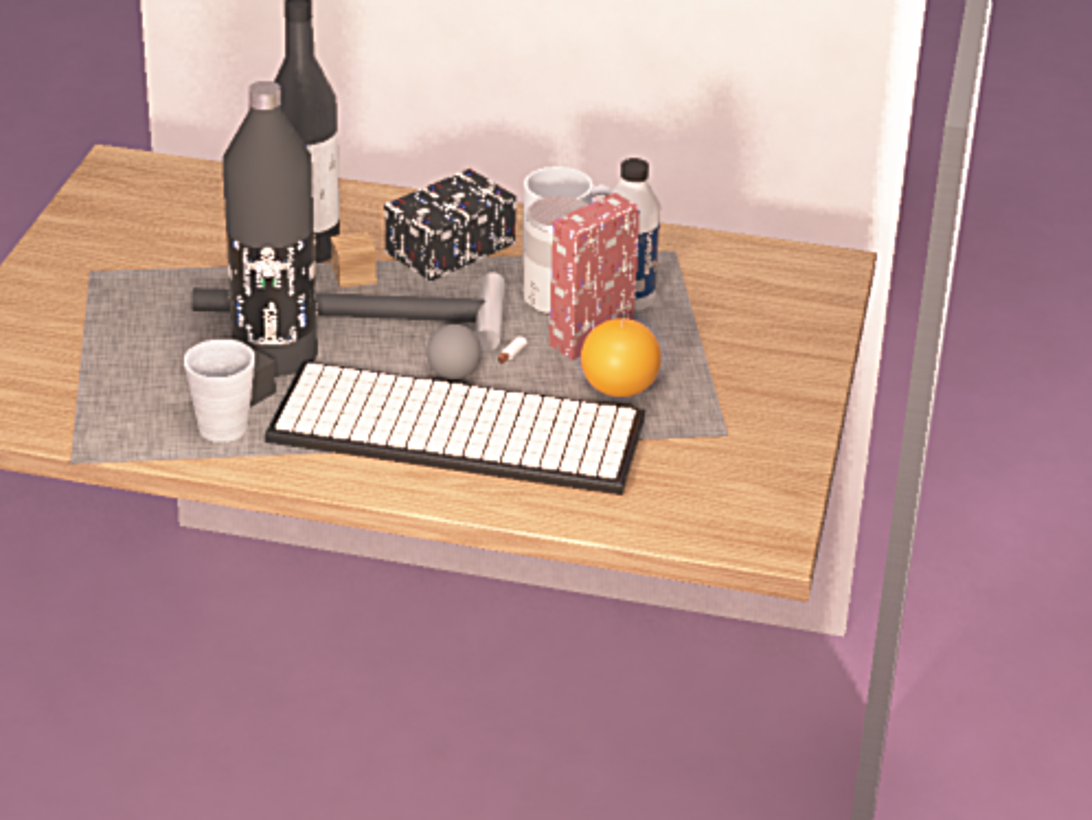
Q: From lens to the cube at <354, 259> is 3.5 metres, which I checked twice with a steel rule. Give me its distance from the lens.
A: 3.5 metres.
